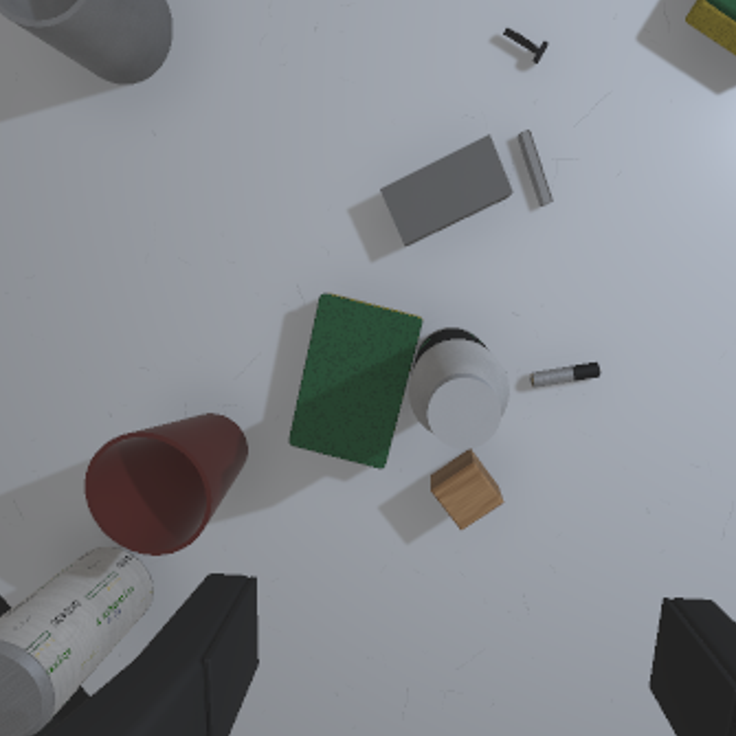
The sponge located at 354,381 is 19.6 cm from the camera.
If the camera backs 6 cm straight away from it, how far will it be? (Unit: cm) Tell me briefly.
That comes to 25.6 cm.
